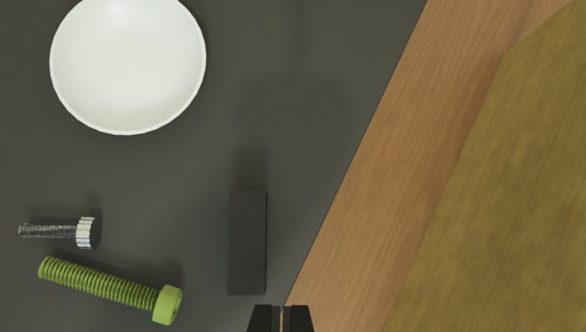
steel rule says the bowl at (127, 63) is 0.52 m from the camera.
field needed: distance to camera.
0.52 m
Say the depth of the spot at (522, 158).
Around 1.02 m
